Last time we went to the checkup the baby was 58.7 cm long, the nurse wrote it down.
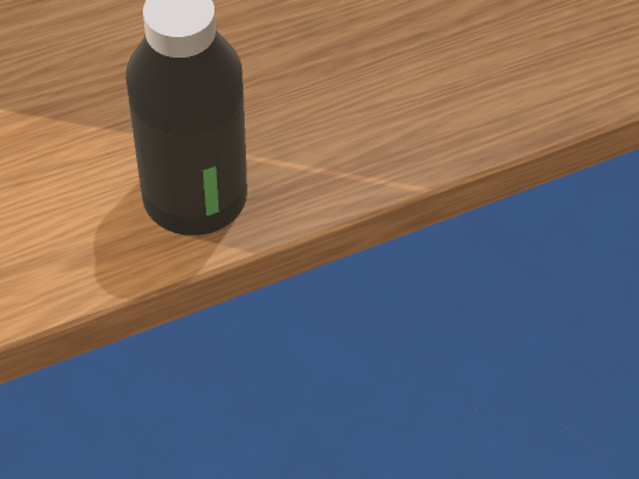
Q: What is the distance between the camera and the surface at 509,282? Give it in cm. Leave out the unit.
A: 156
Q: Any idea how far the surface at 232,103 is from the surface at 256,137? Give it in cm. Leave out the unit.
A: 9.8
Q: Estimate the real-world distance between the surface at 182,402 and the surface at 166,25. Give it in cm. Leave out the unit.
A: 86
